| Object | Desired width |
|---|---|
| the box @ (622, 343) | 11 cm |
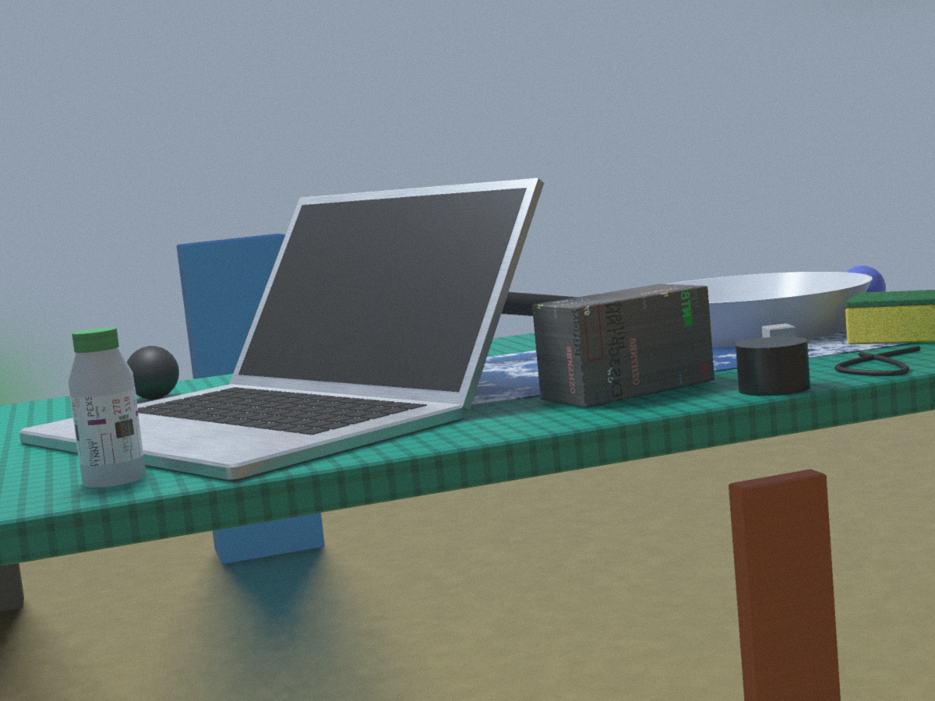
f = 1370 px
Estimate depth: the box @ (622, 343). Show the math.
Physical size ~ 8.6 cm
Endpoints: (615, 290), (633, 396)
Apparent size = sqrt((633 - 615)**2 + (396 - 290)**2) = 108 px
Distance = focal length * physical size / apparent size = 1370 * 8.6 / 108 = 109.1 cm
